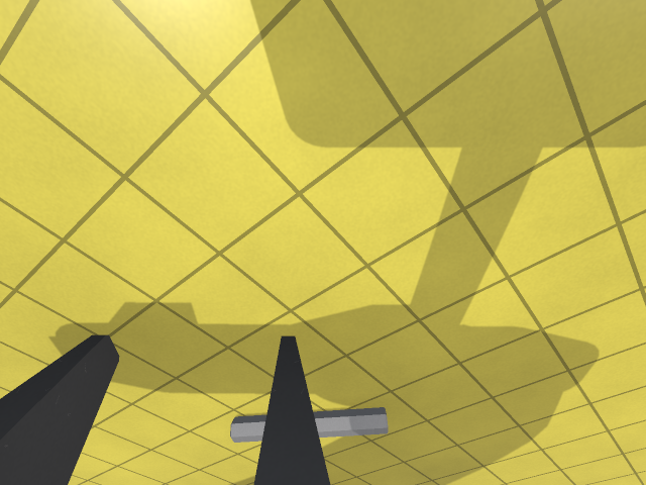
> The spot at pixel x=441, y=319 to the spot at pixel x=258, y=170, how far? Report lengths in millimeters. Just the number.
64
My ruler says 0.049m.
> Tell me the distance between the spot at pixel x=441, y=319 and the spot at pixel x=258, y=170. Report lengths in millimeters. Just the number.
49
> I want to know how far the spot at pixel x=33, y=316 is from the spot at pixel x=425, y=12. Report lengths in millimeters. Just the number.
91
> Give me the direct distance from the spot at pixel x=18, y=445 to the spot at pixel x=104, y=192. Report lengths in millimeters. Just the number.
39
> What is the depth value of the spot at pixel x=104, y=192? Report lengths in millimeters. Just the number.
55
